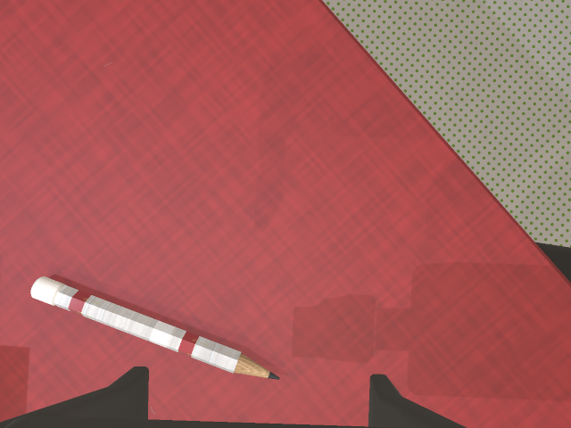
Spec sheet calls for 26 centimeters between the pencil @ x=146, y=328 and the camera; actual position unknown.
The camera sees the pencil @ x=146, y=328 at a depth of 23 centimeters.
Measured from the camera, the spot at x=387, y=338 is 24 centimeters away.
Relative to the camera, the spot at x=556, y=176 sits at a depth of 106 centimeters.
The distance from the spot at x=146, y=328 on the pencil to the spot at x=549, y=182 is 105 centimeters.
